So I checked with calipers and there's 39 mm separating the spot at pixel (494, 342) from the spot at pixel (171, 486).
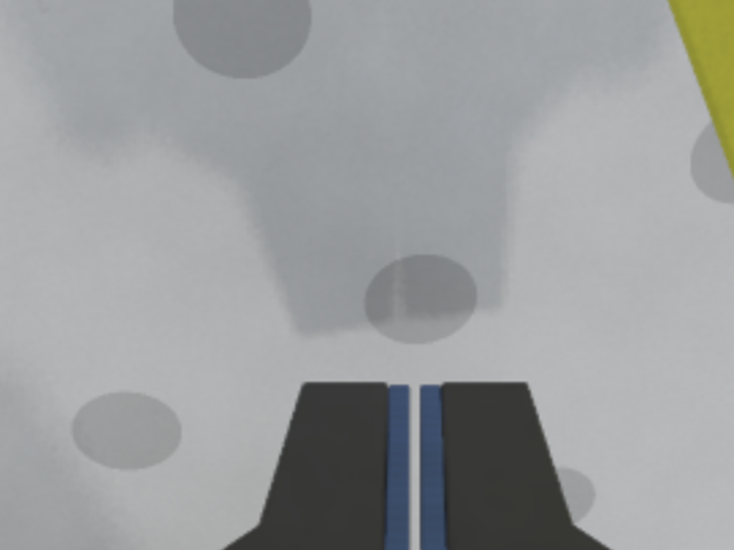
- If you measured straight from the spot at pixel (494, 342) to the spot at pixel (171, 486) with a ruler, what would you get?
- 39 mm.
